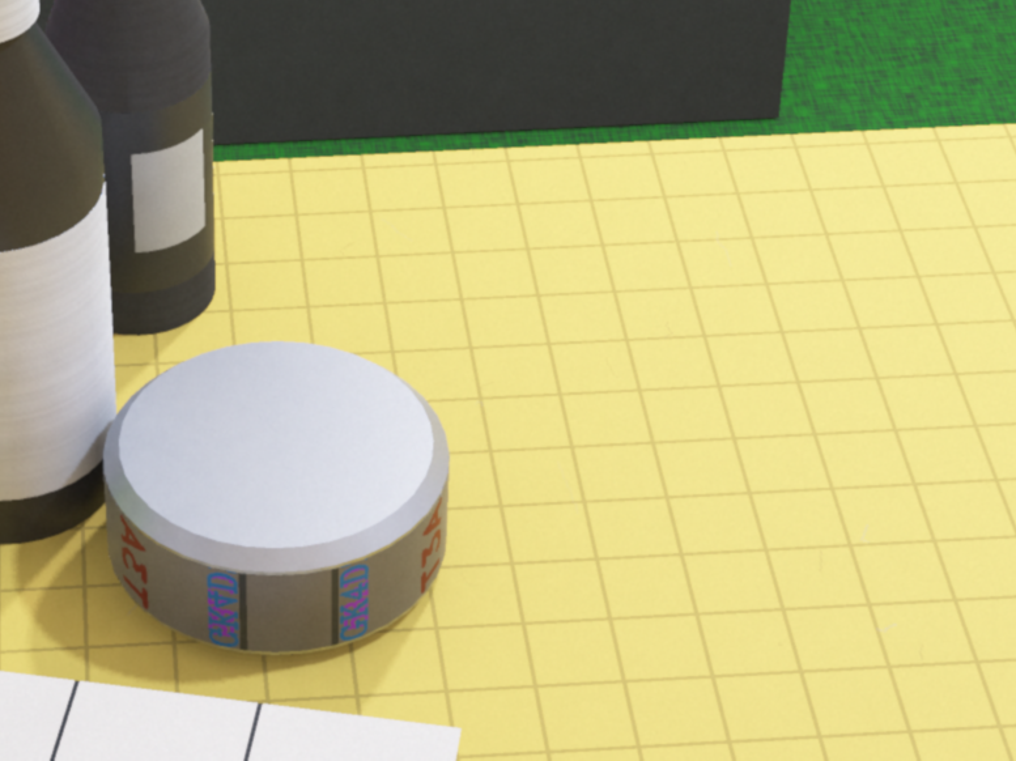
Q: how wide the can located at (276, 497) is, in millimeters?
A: 83
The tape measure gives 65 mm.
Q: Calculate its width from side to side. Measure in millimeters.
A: 65
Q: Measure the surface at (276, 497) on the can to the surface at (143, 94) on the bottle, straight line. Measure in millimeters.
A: 94
